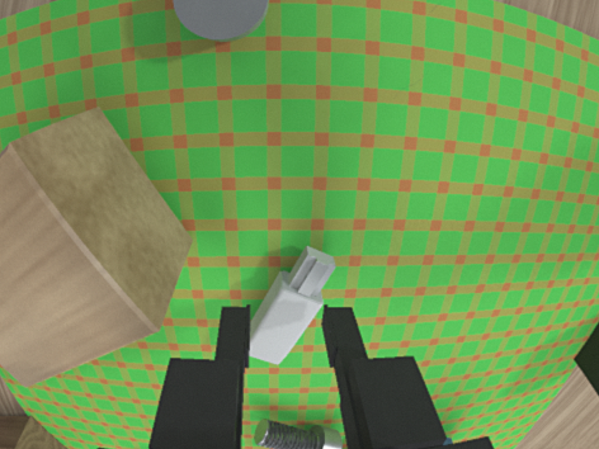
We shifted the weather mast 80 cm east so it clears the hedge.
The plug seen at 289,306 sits 13.2 cm from the camera.
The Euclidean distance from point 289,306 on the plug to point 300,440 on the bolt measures 9.3 cm.
